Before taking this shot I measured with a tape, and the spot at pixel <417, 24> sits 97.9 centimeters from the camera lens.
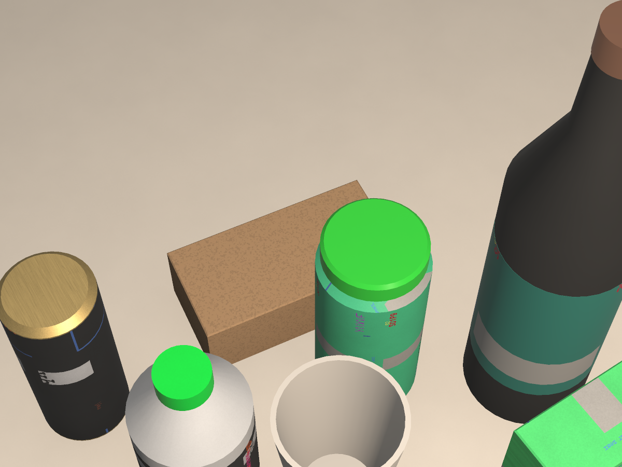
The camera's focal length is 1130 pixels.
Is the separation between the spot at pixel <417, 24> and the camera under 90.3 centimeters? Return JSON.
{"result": false}
